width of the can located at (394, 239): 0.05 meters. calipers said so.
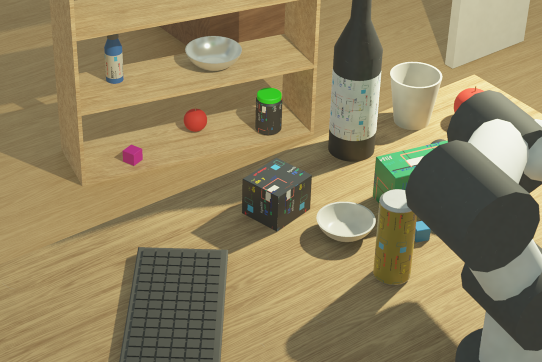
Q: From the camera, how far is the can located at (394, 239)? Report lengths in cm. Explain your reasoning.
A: Real size ≈ 5.0 cm, as given
Edge pixels: (376, 235), (414, 239)
Size in the image = √((414 − 376)² + (239 − 235)²) = 38 px
Focal length ≈ 1290 px
Distance from the camera = focal length × real size ÷ size in the image = 1290 × 5.0 ÷ 38 = 169.7 cm
